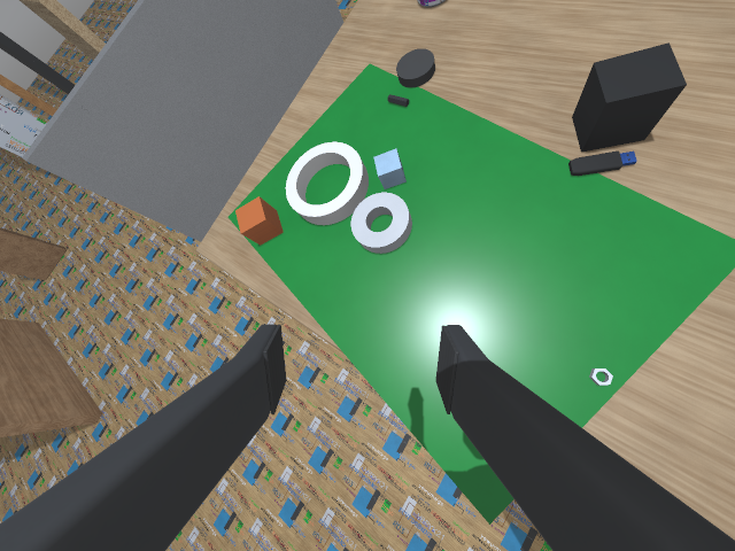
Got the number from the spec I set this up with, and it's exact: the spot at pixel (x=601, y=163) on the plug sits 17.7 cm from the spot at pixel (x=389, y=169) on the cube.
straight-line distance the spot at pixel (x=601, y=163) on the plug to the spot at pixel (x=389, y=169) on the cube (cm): 17.7
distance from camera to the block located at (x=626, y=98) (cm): 20.7
